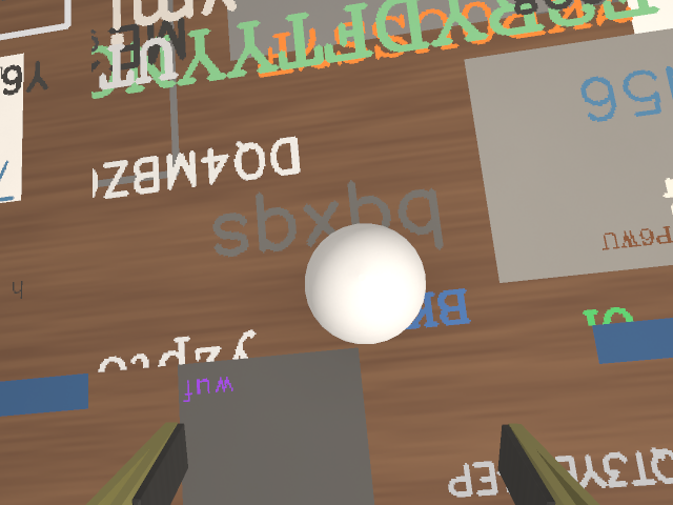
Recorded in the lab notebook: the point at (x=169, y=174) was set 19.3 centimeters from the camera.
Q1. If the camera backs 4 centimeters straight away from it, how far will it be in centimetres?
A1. It works out to 23.3 centimeters.

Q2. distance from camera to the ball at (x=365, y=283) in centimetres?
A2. 13.5 centimeters.

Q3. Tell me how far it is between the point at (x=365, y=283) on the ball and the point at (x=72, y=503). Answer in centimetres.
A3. Straight line: 15.1 centimeters.

